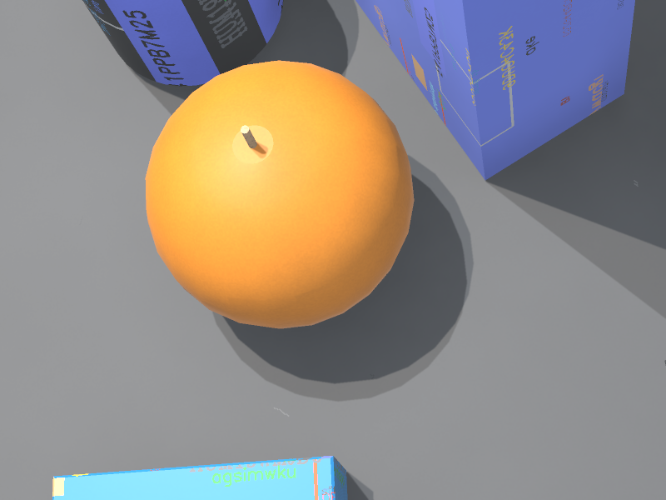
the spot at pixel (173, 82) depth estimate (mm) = 454
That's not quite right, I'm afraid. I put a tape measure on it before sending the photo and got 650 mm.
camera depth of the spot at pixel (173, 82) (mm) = 650
